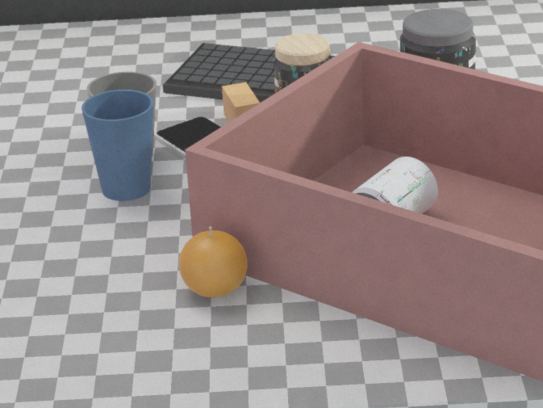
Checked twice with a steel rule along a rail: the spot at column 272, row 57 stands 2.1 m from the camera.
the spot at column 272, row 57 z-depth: 2.1 m
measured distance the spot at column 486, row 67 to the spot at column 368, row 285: 0.65 m
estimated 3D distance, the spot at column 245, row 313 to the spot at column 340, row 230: 0.14 m
